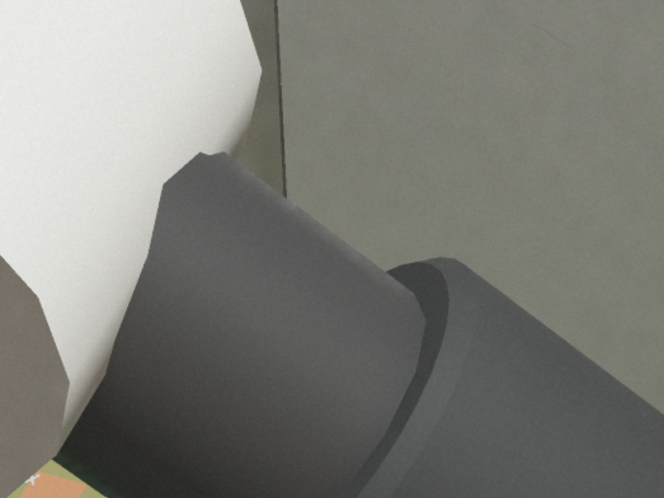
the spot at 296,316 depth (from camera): 611 mm
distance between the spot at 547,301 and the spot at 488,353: 301 mm
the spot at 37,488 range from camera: 957 mm
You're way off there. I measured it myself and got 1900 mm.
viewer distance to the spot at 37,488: 1900 mm
